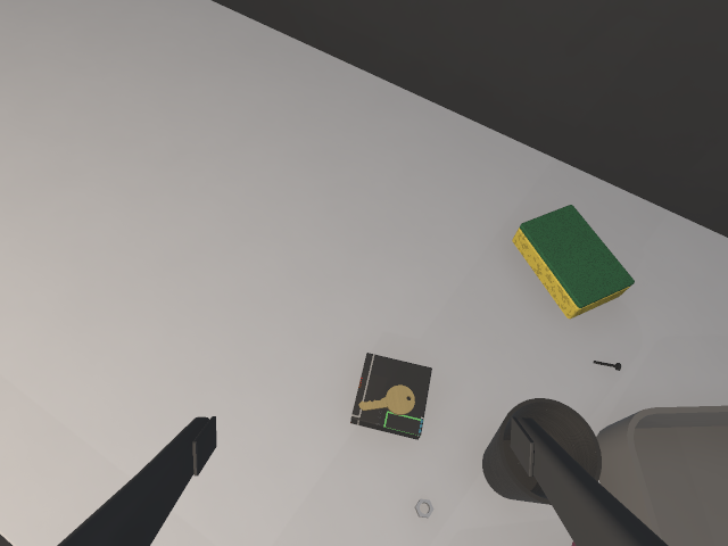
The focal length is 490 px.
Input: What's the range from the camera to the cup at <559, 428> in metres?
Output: Roughly 0.375 m.
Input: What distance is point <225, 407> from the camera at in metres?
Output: Roughly 0.431 m.
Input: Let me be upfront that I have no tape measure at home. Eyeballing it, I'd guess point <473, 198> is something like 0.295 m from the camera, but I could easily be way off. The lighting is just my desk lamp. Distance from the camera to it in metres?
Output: Roughly 0.561 m.
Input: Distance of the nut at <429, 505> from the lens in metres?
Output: Roughly 0.394 m.
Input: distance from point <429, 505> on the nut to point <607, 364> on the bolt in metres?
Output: Roughly 0.217 m.
